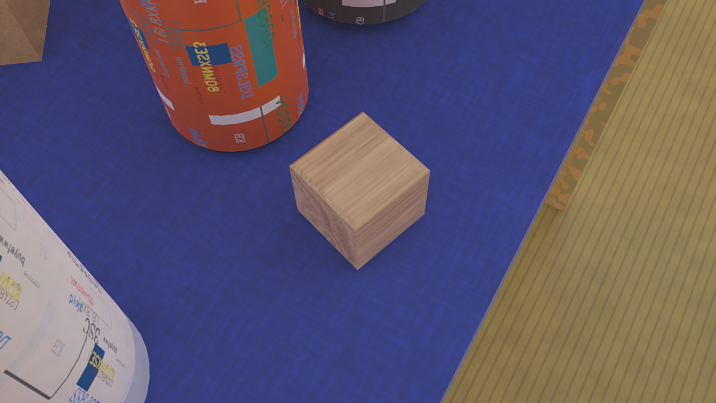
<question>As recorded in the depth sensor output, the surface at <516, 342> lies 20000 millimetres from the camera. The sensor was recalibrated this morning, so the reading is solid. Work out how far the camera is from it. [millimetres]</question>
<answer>About 1068 millimetres, going by the photo. Is 20000 millimetres a typo?</answer>
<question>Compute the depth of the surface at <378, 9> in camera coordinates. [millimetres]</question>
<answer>267 millimetres or so.</answer>
